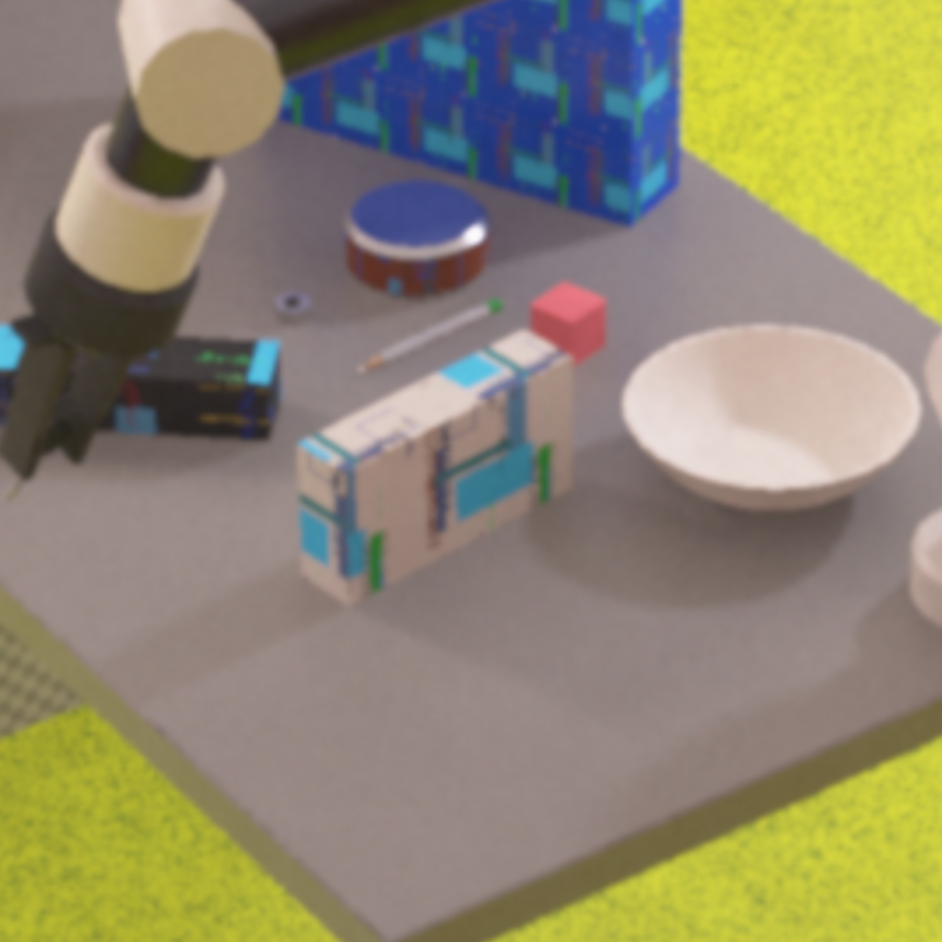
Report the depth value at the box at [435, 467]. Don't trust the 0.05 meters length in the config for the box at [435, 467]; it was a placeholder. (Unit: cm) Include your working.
True size ≈ 16.9 cm
Opposite edges: (302, 535), (568, 402)
Apparent size = sqrt((568 - 302)^2 + (535 - 402)^2) = 297 px
Focal length ≈ 5140 px
Distance = focal length * true size / apparent size = 5140 * 16.9 / 297 = 292.5 cm
